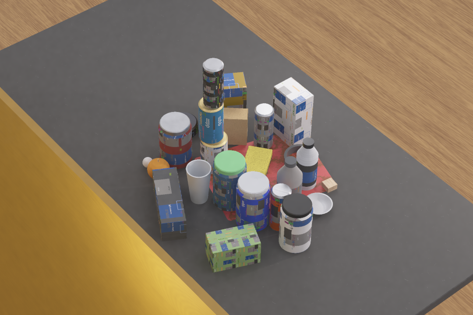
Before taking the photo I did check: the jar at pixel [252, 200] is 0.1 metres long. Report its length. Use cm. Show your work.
Physical size = 10.0 cm (your figure)
So the length is 10.0 cm.
